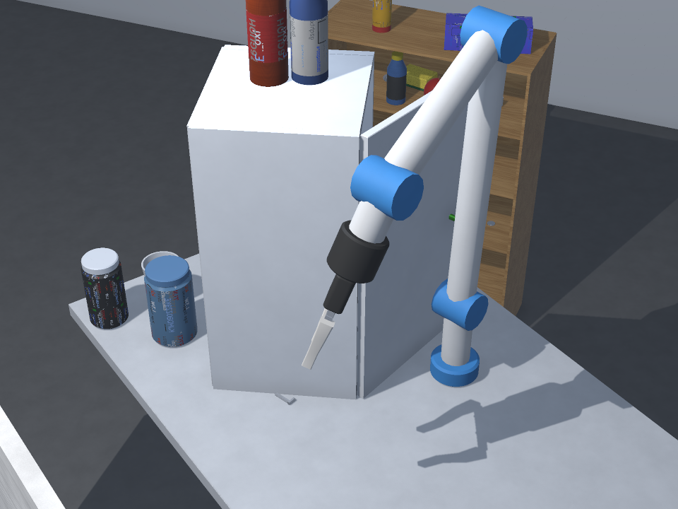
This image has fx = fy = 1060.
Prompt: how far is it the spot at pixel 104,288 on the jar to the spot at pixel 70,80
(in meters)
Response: 2.84 metres

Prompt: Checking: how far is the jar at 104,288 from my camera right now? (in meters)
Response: 1.88 metres

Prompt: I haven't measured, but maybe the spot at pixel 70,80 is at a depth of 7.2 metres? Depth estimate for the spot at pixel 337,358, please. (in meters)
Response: 1.74 metres

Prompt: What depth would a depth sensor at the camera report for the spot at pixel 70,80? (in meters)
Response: 4.51 metres

